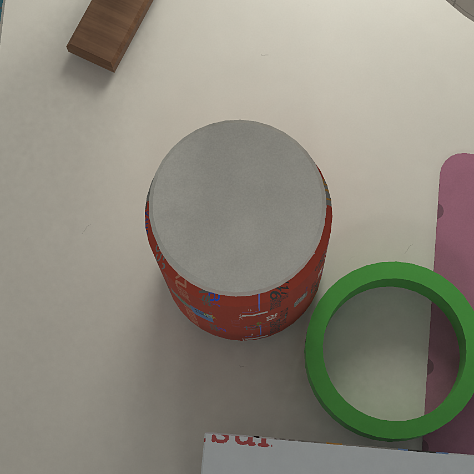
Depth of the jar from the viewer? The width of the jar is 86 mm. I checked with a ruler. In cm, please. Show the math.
Physical span = 8.6 cm (from the question)
Opposite edges: (159, 265), (328, 191)
Span in the image = √((328 − 159)² + (265 − 191)²) = 184 px
Focal length ≈ 1250 px
Depth = focal length × physical span ÷ span in the image = 1250 × 8.6 ÷ 184 = 58.4 cm
